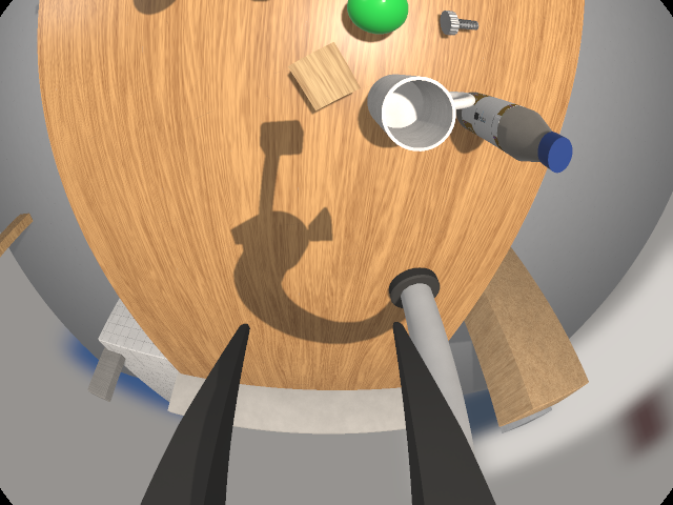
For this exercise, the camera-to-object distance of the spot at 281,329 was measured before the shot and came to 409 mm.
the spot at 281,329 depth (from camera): 409 mm.
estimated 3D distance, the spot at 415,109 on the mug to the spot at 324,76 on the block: 89 mm.
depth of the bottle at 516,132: 124 mm.
